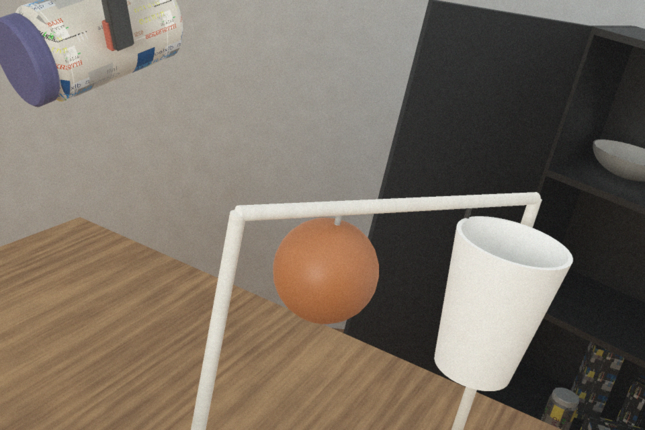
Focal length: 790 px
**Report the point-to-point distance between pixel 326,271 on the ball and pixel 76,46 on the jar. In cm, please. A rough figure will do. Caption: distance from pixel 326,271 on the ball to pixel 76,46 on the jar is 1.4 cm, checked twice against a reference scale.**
That 1.4 cm doesn't fit this picture. I'd estimate 24 cm.

